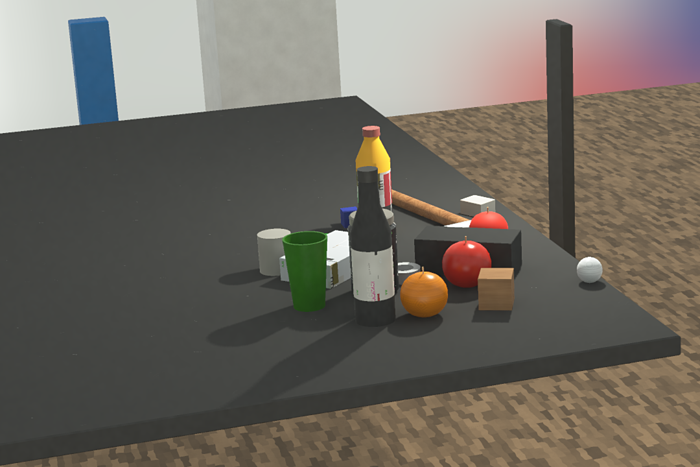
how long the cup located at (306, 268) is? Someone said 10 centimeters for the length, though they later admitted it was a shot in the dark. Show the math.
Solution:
Distance from the camera ≈ 231.3 cm
Edge pixels: (304, 231), (304, 311)
Span in the image = 311 - 231 = 80 px
Focal length ≈ 1530 px
True span = distance from the camera × span in the image / focal length = 231.3 × 80 / 1530 = 12.1 cm
